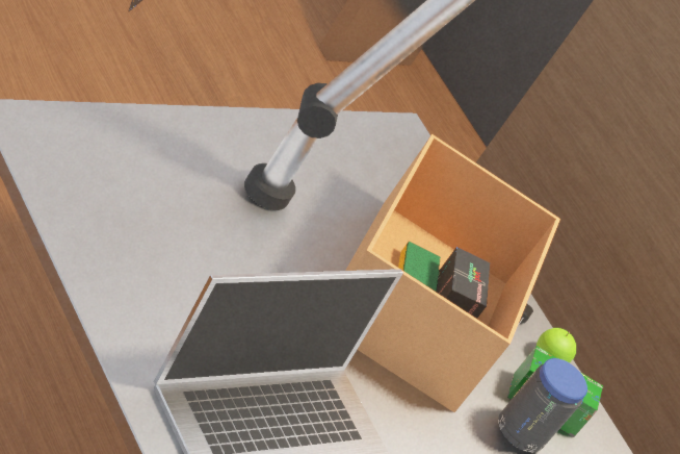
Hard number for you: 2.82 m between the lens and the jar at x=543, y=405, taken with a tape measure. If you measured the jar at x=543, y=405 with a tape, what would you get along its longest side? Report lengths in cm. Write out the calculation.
Depth ≈ 282.0 cm (given)
Endpoints: (510, 442), (574, 367)
Size in the image = √((574 - 510)² + (442 - 367)²) = 99 px
Focal length ≈ 1810 px
True size = depth × size in the image / focal length = 282.0 × 99 / 1810 = 15.4 cm
